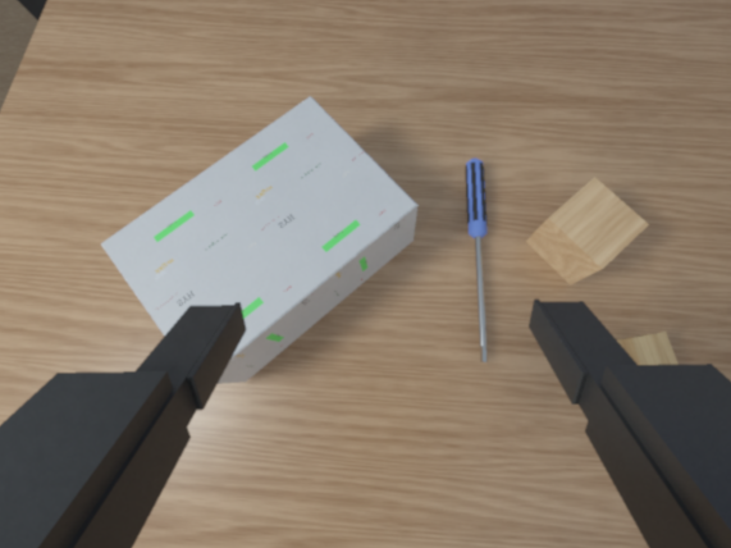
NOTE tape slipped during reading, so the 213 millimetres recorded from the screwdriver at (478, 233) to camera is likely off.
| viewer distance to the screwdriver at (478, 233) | 247 millimetres. |
